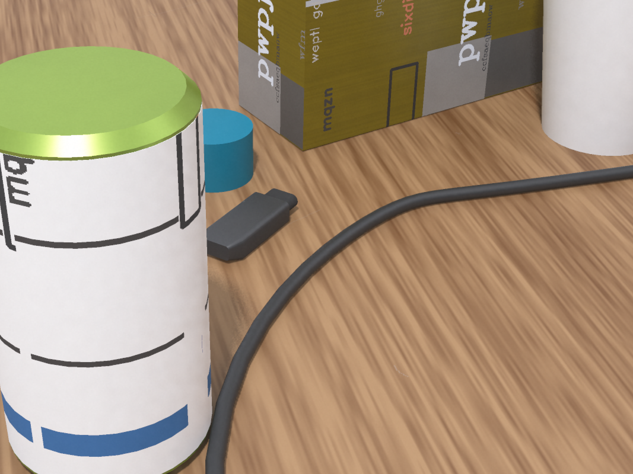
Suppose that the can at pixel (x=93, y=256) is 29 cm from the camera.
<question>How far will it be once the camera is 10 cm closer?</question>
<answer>19 cm.</answer>
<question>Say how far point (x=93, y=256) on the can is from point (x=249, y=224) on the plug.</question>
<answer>~16.5 cm.</answer>
